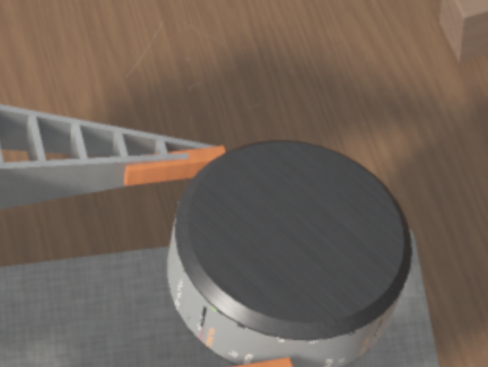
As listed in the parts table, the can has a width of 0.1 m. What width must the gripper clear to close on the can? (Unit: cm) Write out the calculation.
Physical size ≈ 10.0 cm (your figure)
Answer: 10.0 cm
